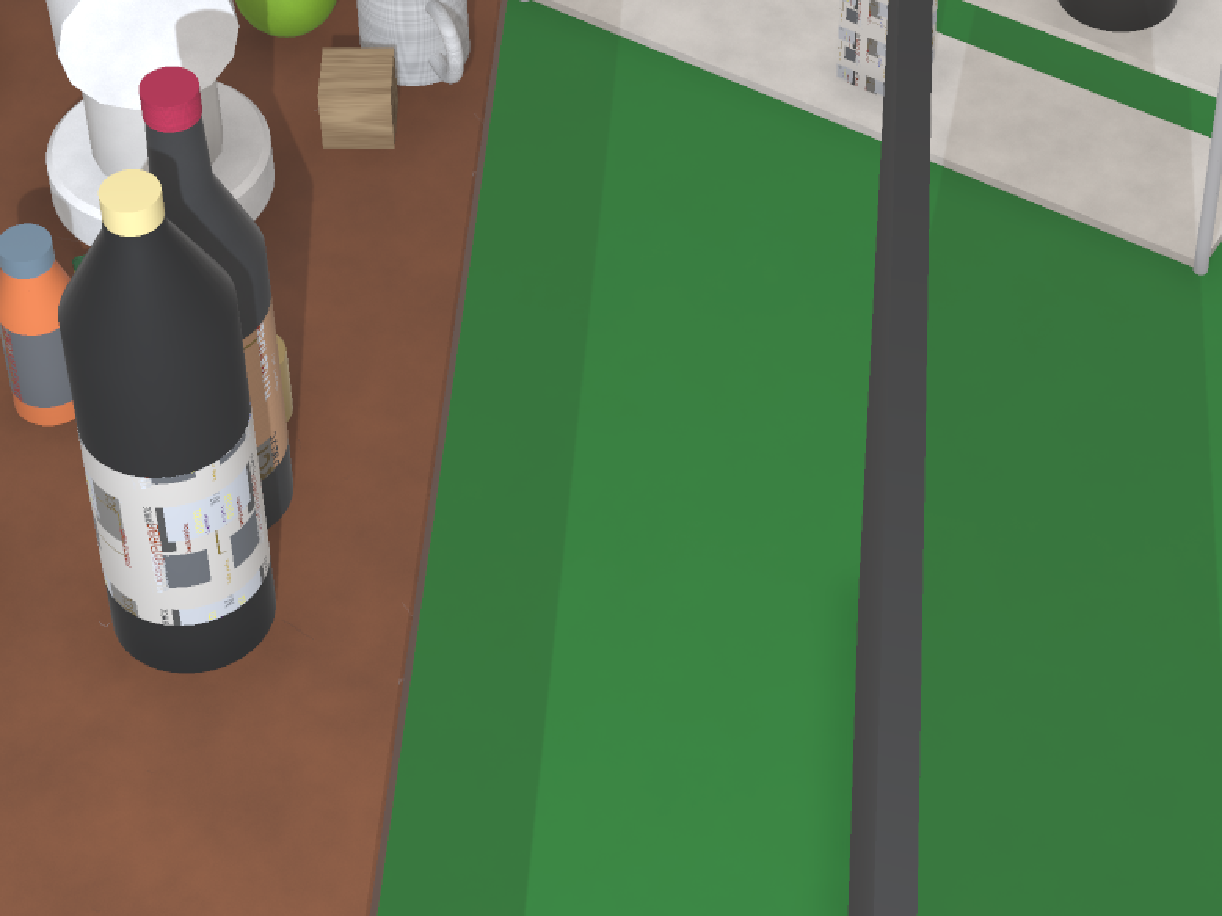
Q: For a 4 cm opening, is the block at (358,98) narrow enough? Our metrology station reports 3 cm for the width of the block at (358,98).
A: yes
